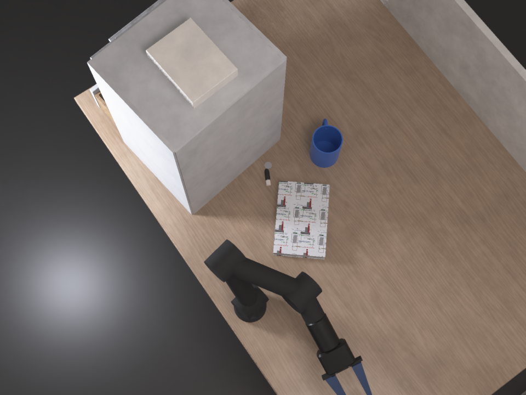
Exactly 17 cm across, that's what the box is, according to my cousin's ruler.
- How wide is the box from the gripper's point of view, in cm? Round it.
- The answer is 17 cm.
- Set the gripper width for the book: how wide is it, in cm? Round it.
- 14 cm wide.
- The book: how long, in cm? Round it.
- 21 cm end to end.
